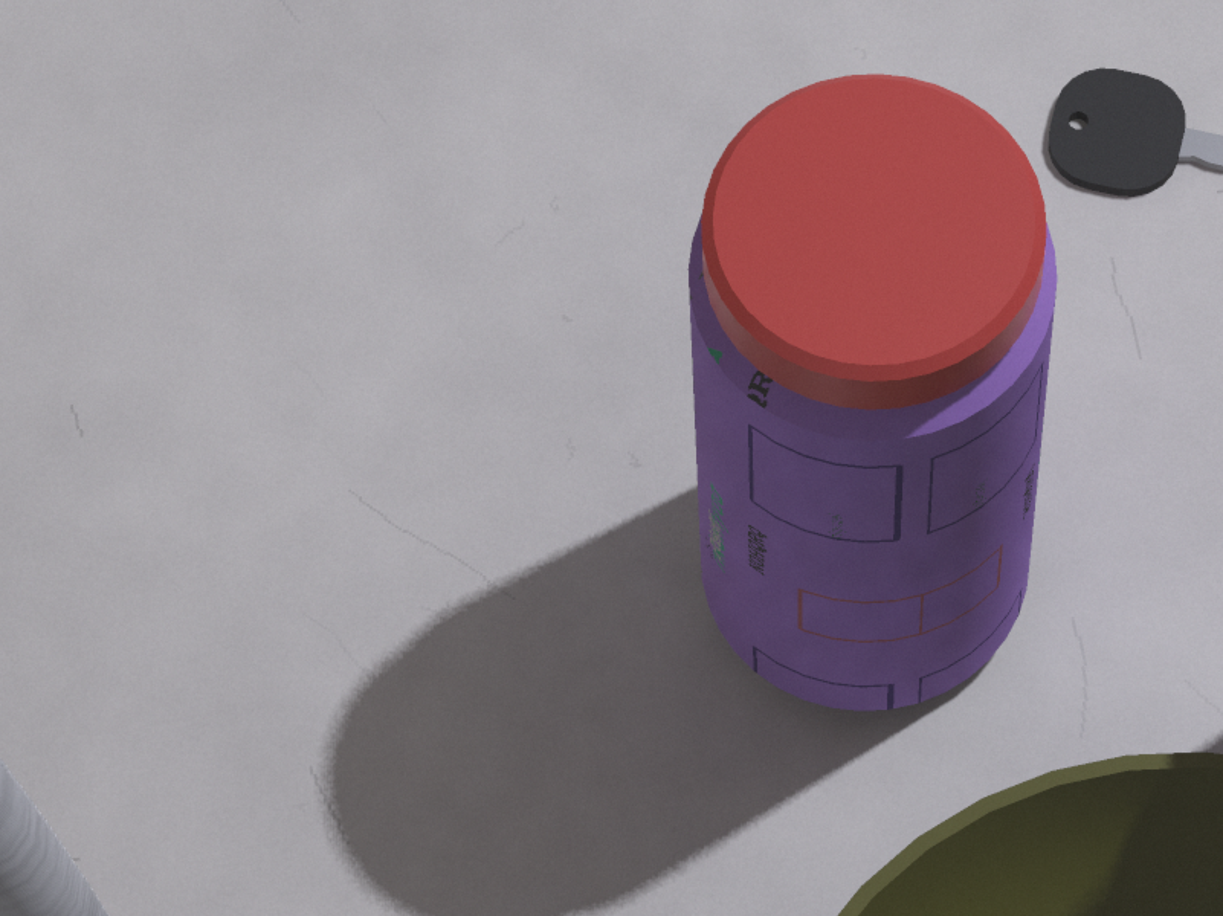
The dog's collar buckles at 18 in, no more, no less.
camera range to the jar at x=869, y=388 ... 35 in.
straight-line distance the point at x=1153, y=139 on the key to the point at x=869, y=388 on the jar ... 8 in.
